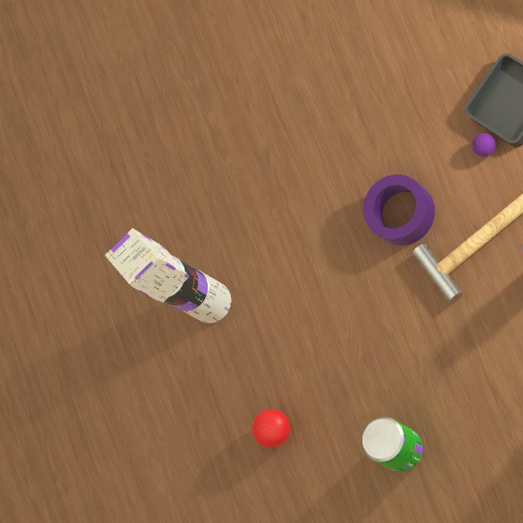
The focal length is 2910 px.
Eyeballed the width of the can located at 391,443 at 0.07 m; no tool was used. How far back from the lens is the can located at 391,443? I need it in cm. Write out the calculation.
True size ≈ 7.1 cm
Opposite edges: (381, 463), (402, 424)
Size in the image = √((402 − 381)² + (463 − 424)²) = 44 px
Depth = focal length × true size ÷ size in the image = 2910 × 7.1 ÷ 44 = 469.6 cm
